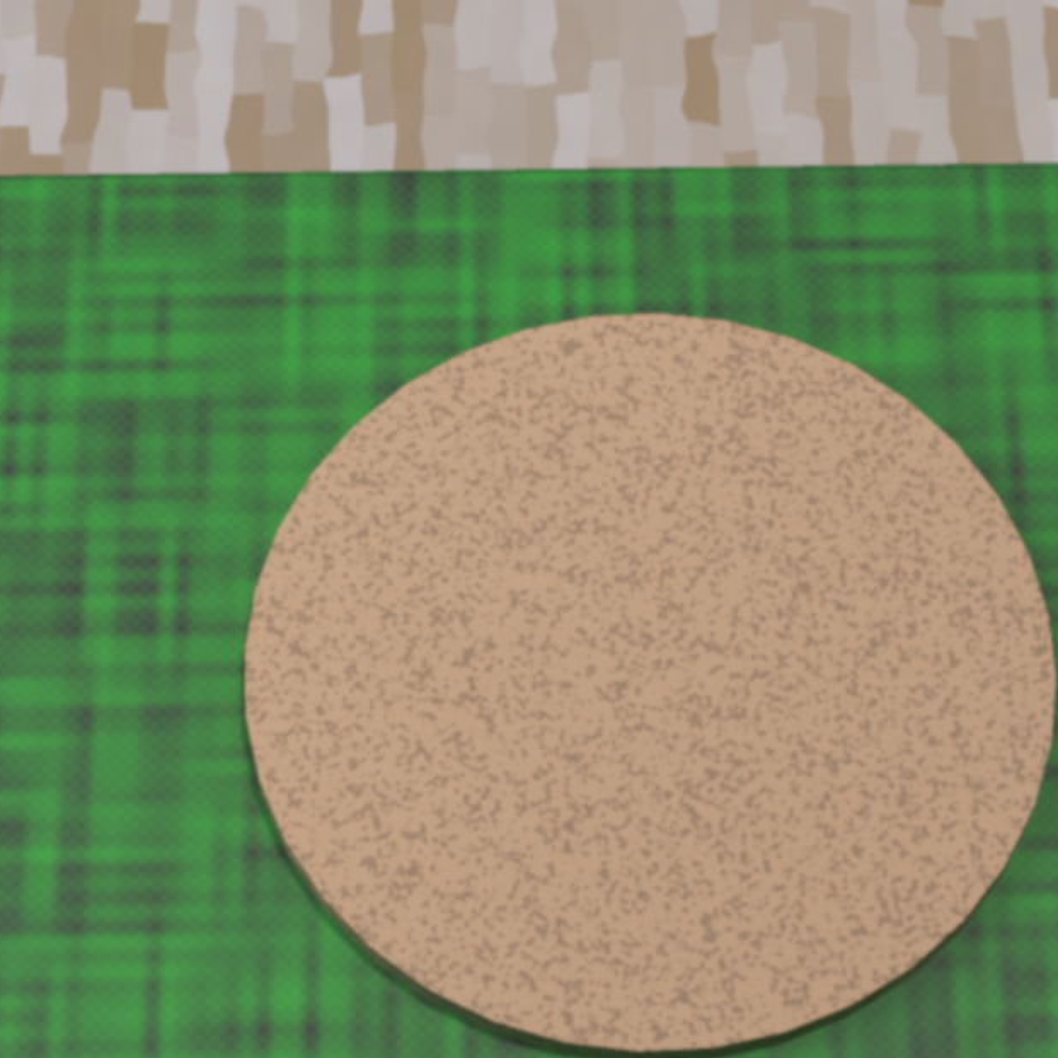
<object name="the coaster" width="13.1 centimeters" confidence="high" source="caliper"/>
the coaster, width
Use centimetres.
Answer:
13.1 centimeters wide.
